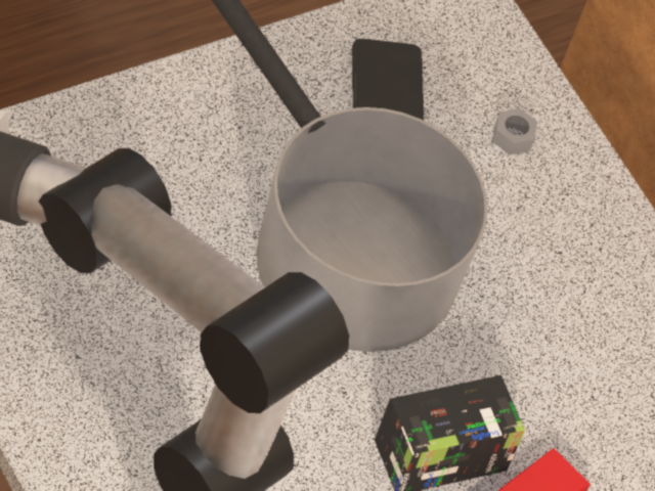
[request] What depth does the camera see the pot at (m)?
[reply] Roughly 3.26 meters.
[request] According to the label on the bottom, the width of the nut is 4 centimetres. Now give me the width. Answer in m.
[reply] 0.04 meters.
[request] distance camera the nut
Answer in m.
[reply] Roughly 3.31 meters.
